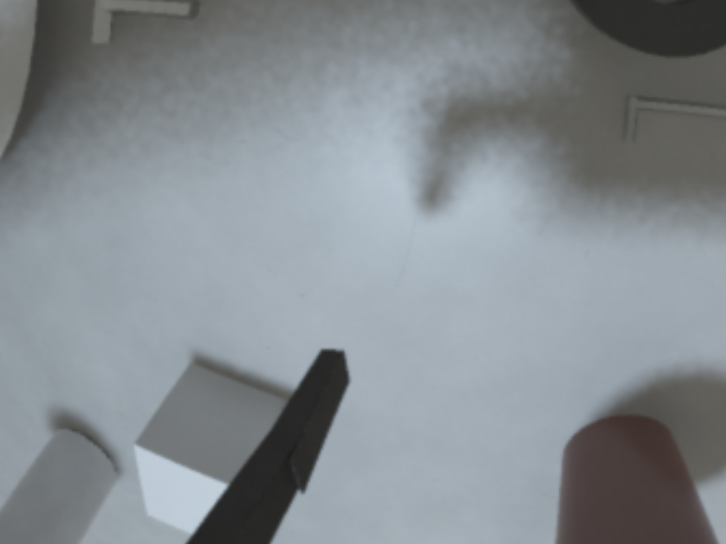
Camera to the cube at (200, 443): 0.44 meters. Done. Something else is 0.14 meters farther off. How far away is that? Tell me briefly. That would be 0.58 meters.
